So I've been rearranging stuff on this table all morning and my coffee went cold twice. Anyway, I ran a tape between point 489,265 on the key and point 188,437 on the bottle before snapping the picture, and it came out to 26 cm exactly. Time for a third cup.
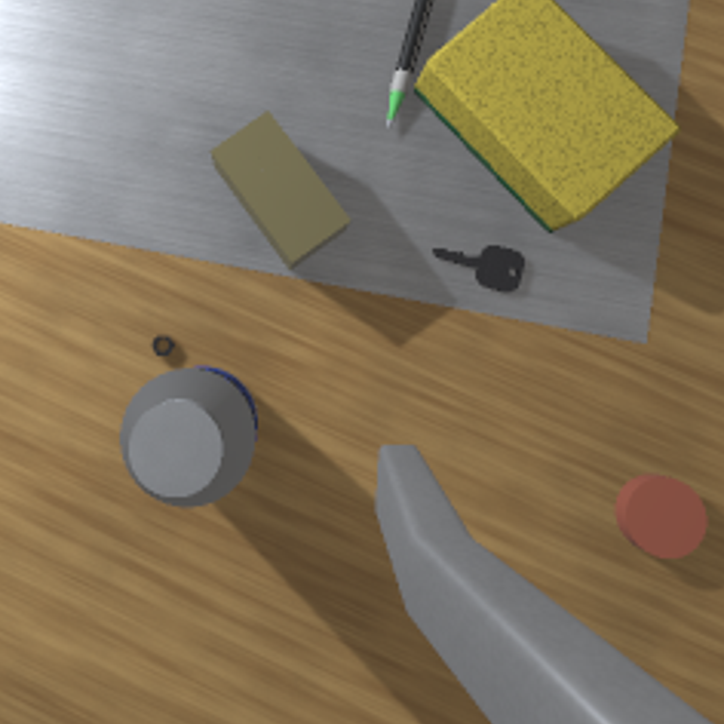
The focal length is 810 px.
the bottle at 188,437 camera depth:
34.4 cm.
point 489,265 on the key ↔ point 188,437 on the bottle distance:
26 cm.
